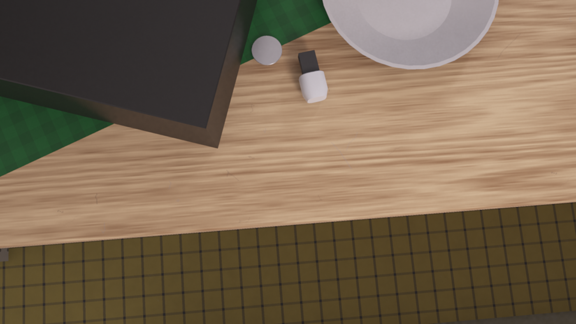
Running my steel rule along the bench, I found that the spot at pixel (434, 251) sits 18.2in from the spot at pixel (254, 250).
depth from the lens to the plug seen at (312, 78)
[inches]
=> 17.8in
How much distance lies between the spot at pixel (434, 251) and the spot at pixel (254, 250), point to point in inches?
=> 18.2in
